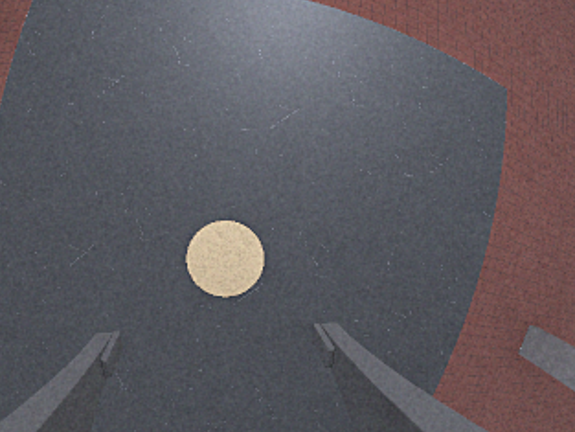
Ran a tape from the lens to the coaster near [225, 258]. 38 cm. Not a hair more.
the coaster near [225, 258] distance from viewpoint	38 cm
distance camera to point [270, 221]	39 cm
